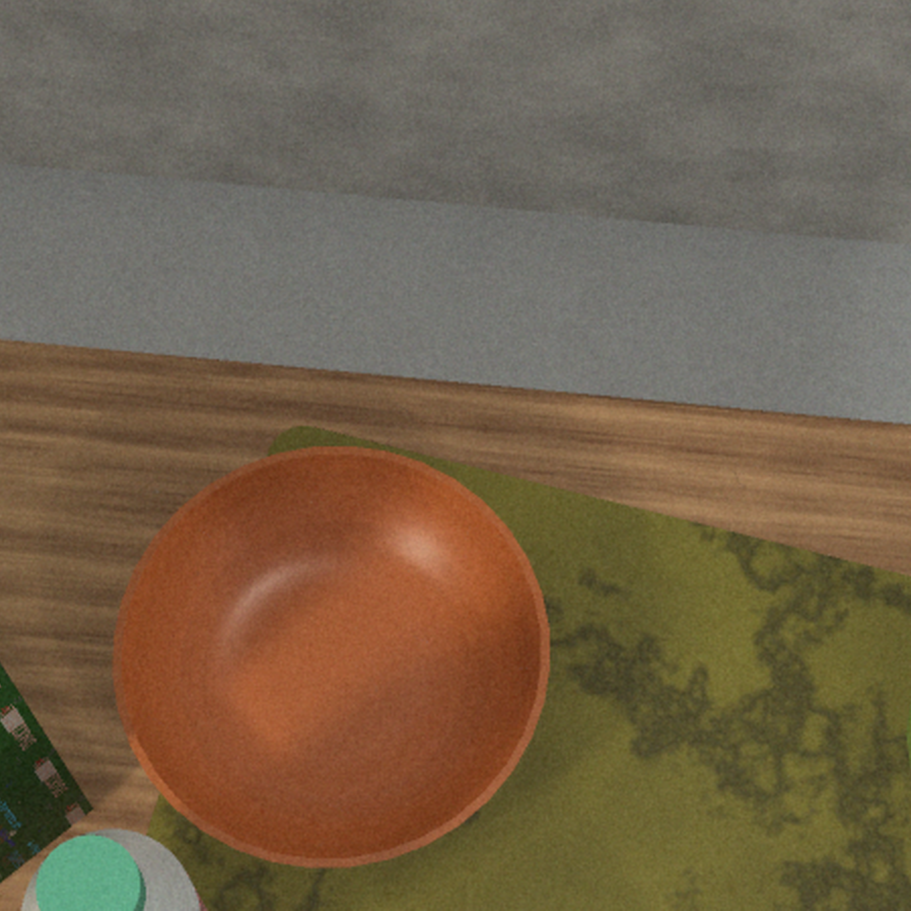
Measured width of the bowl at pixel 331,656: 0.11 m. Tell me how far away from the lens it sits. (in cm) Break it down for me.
True size ≈ 11.0 cm (as stated)
Endpoints: (114, 657), (548, 657)
Apparent size = 548 - 114 = 434 px
Focal length ≈ 2940 px
Depth = focal length × true size / apparent size = 2940 × 11.0 / 434 = 74.5 cm
